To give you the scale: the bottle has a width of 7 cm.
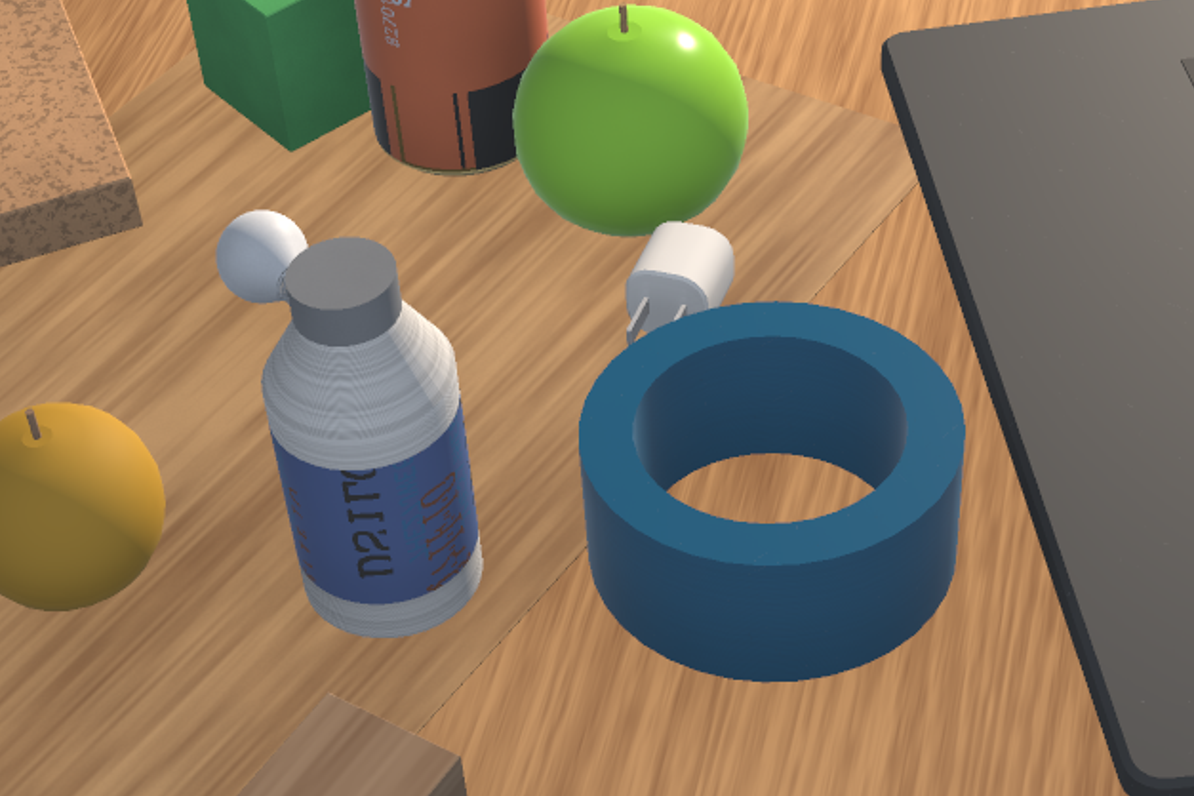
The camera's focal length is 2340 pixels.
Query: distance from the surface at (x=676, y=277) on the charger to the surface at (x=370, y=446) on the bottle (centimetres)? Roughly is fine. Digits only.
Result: 21
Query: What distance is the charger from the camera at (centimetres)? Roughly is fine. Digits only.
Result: 99
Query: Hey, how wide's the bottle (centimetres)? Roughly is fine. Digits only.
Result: 7
